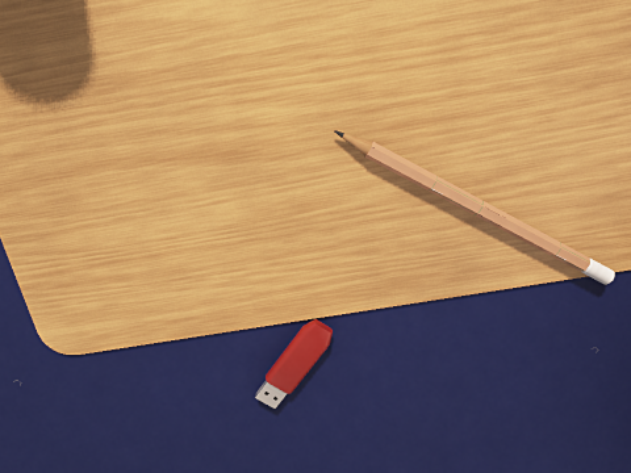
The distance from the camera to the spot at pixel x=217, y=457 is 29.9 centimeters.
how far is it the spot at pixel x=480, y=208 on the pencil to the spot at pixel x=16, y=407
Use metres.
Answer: 0.254
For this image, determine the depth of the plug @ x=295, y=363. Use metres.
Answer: 0.268
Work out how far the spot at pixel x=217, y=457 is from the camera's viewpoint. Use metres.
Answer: 0.299
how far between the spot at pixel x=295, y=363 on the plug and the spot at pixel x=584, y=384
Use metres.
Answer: 0.15
